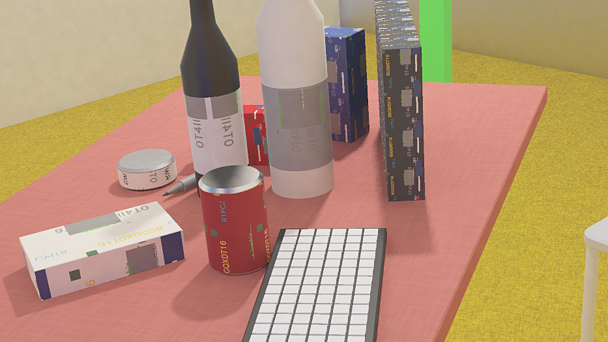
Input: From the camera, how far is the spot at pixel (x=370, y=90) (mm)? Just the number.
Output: 1590
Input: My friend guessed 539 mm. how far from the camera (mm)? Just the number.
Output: 1590
